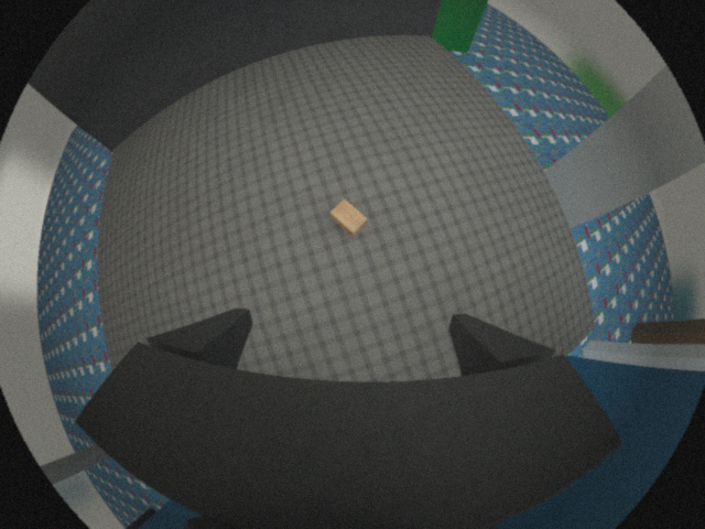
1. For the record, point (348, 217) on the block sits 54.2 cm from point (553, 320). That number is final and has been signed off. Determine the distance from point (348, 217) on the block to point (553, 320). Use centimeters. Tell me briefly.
Based on your figure, 54.2 cm.
